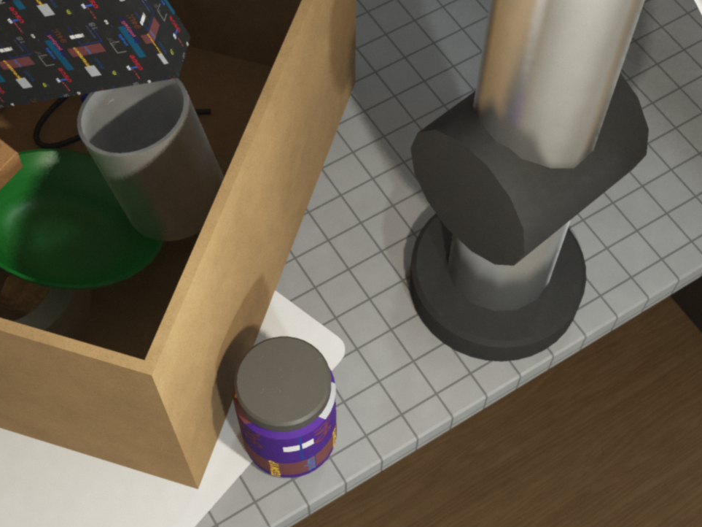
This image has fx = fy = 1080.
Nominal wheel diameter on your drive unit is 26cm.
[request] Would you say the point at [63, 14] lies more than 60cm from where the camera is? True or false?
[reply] True
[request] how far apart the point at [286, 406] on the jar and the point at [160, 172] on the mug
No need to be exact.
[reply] 19cm
